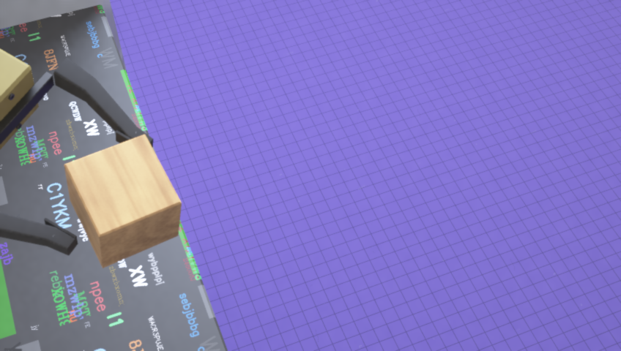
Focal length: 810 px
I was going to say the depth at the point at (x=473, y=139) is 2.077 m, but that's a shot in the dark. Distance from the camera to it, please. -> around 1.659 m
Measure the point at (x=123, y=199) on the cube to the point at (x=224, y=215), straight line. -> around 1.02 m
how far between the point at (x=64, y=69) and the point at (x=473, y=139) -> around 1.192 m
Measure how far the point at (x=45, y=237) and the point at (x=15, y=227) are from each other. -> around 0.02 m
